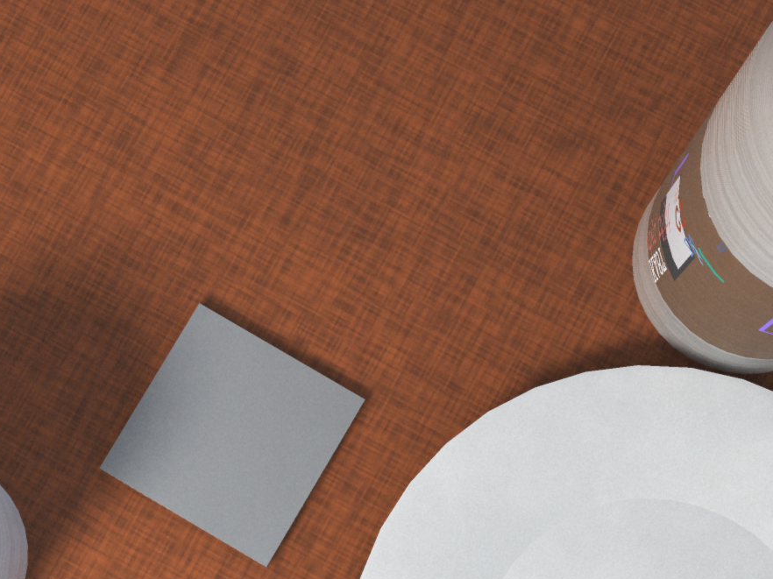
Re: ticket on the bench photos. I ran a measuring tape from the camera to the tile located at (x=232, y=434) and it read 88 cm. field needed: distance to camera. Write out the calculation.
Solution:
Distance = 88.0 cm (given)
No estimate is needed, so the answer is 88.0 cm.
